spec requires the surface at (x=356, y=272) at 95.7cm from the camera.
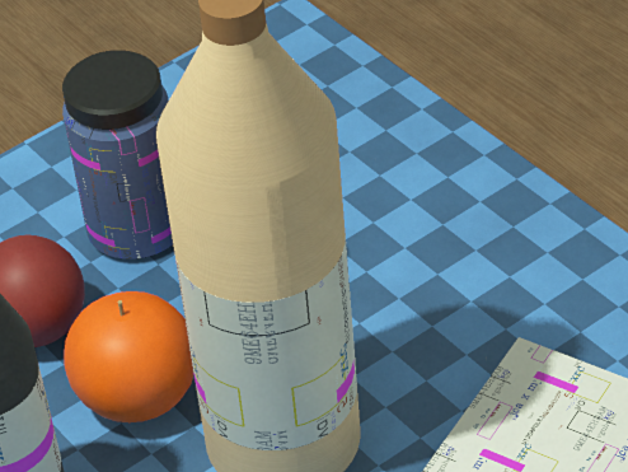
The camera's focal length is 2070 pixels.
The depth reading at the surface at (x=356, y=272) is 126cm.
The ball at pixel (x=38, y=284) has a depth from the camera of 118.9cm.
